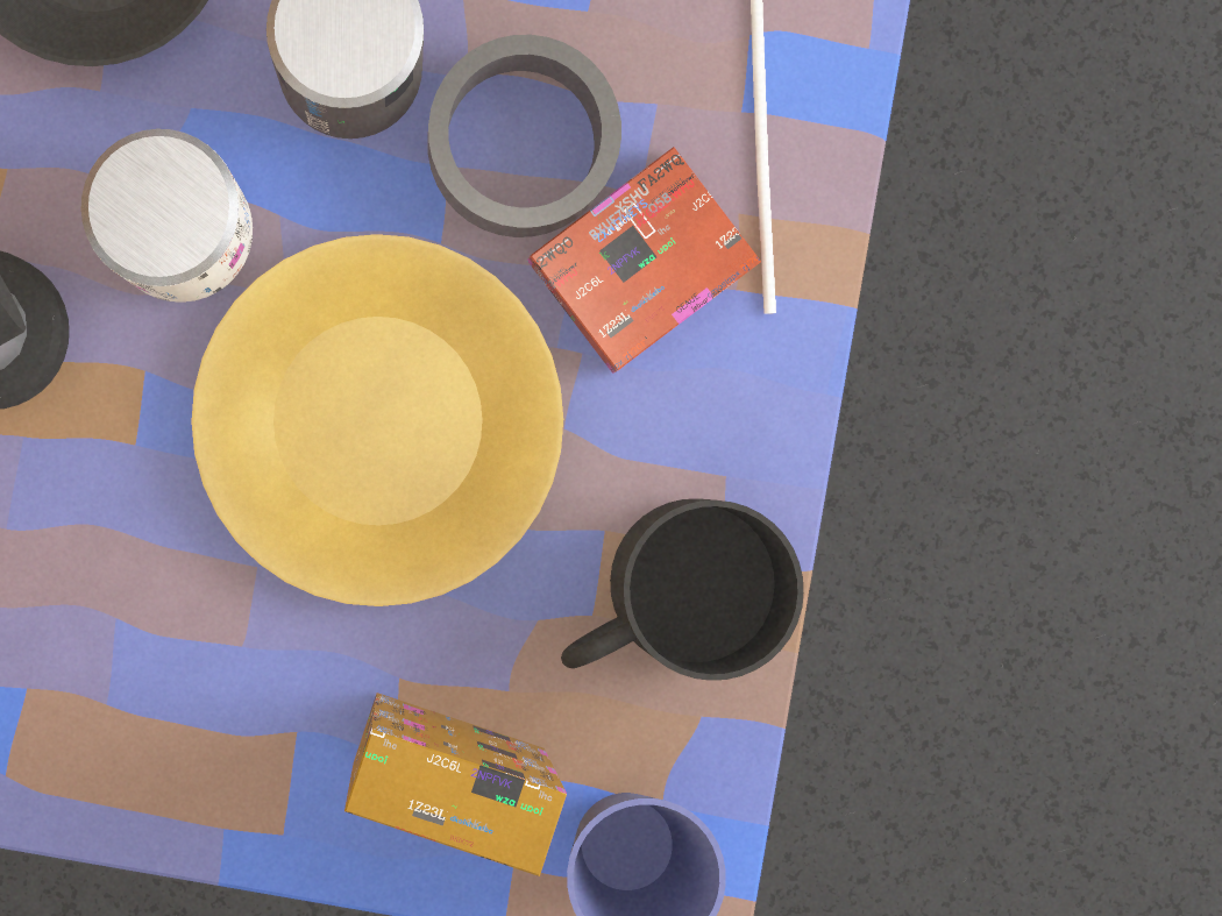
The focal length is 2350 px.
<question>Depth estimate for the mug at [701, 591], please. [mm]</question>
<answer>1205</answer>
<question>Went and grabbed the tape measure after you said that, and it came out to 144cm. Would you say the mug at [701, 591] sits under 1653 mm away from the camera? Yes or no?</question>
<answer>Yes</answer>
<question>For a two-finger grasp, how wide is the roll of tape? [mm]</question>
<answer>113</answer>
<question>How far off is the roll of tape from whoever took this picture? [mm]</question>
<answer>1410</answer>
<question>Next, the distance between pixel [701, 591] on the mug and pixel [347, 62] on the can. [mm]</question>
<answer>391</answer>
